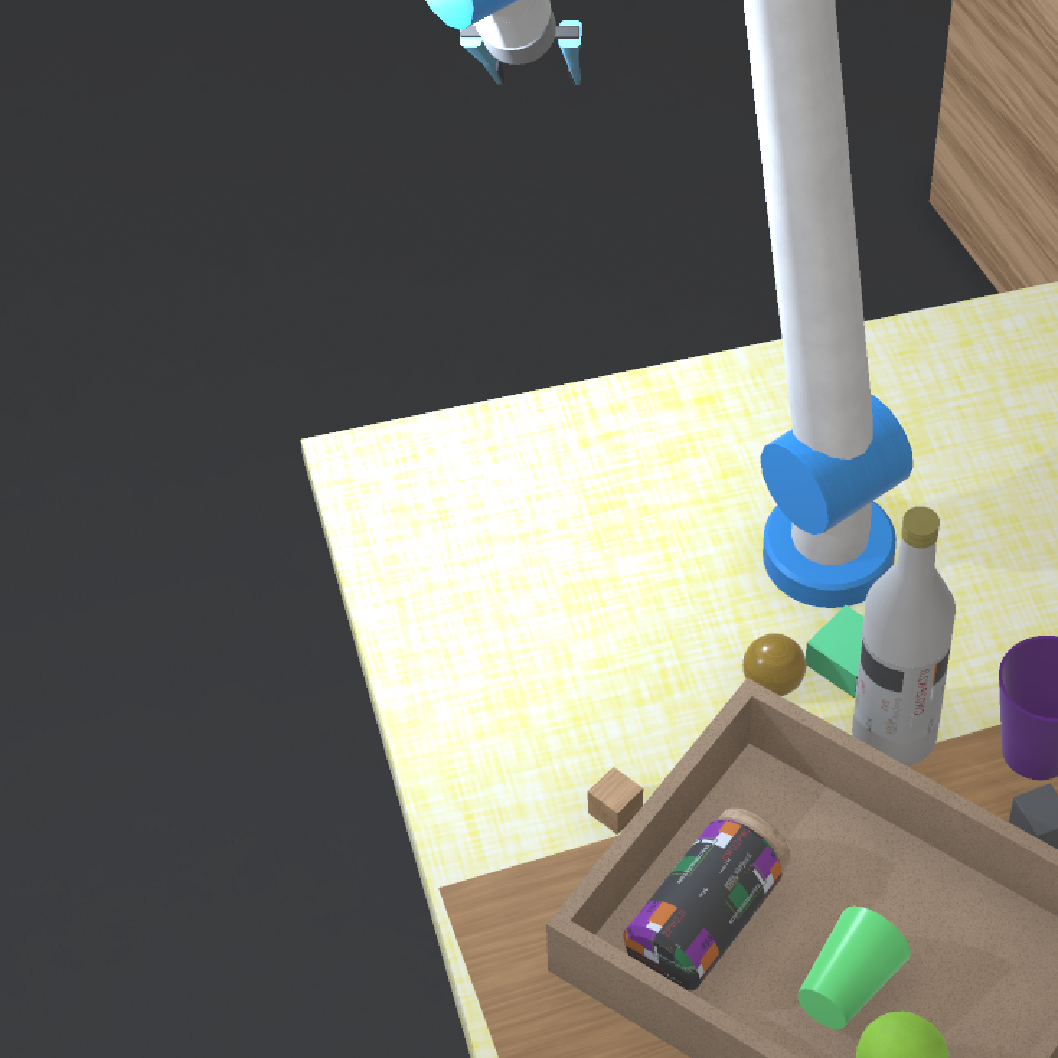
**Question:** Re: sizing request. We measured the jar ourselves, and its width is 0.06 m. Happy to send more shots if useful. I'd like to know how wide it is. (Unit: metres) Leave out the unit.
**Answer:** 0.06

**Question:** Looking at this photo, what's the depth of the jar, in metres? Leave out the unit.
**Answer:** 1.99

